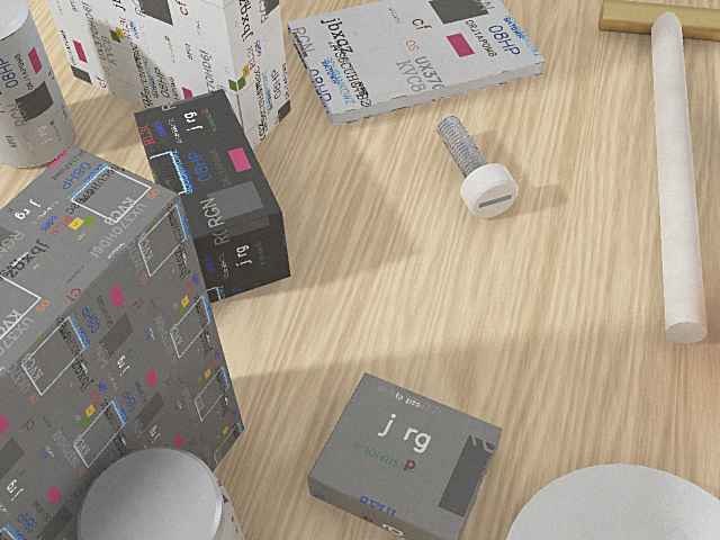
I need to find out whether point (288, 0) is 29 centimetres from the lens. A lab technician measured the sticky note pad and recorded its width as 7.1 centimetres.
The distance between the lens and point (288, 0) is 79 centimetres.
